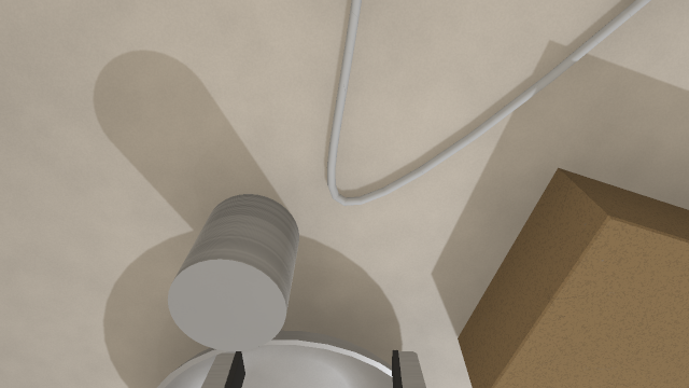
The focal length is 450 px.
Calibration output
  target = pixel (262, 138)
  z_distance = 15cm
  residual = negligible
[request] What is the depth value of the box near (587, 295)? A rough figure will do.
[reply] 14cm
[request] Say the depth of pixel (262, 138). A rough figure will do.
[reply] 15cm
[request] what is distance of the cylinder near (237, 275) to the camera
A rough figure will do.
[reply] 13cm
